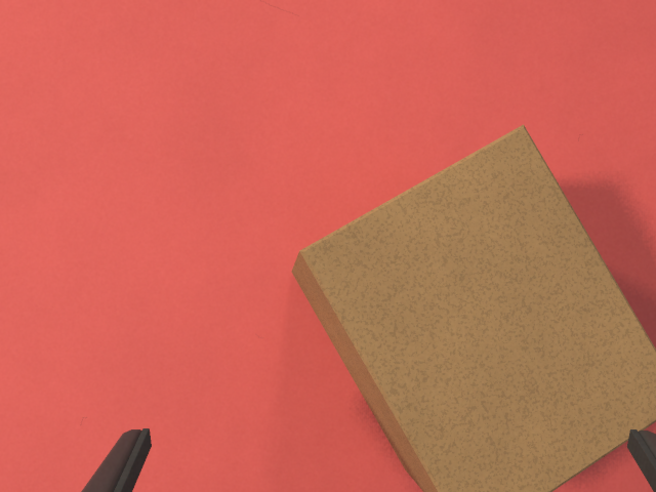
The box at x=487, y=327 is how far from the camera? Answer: 16.4cm
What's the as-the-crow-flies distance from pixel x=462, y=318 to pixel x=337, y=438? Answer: 9.6cm
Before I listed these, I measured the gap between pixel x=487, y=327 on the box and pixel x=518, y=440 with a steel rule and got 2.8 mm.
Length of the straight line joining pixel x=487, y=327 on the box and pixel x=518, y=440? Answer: It looks closer to 2.8cm, so I'd double-check that 2.8 mm.
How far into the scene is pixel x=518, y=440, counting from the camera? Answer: 16.2cm
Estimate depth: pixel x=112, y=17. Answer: 24.8cm
